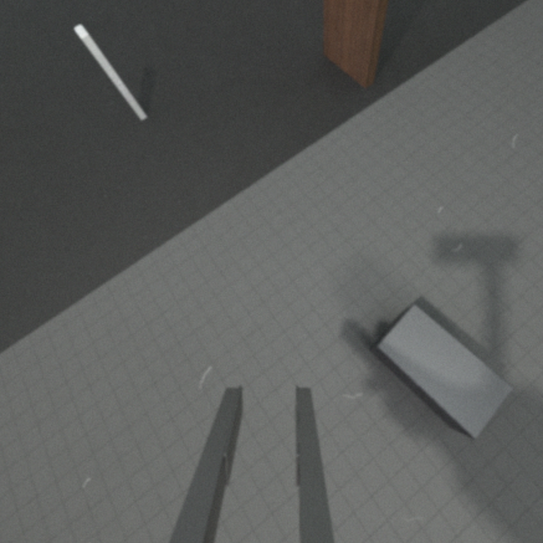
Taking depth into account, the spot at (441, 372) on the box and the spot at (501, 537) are 5 inches apart.
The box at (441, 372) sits 8 inches from the camera.
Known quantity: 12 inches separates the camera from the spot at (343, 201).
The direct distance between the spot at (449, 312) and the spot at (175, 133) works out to 63 inches.
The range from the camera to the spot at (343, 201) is 12 inches.
